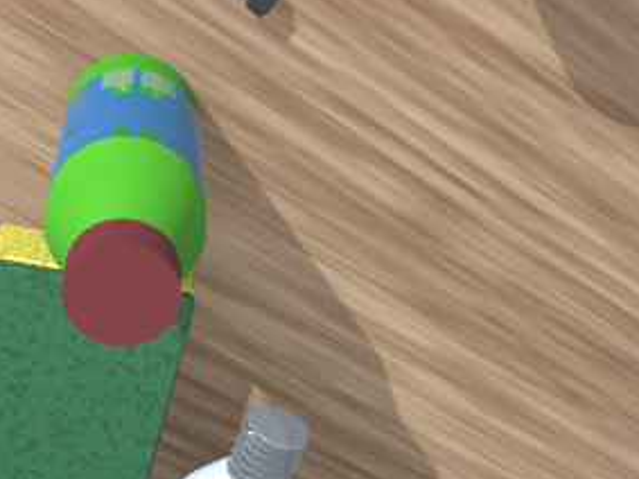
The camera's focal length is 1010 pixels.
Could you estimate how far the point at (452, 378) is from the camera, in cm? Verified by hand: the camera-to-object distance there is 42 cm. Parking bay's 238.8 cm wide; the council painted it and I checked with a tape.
42 cm.
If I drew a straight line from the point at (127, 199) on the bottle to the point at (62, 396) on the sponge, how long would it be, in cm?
Approx. 13.1 cm.
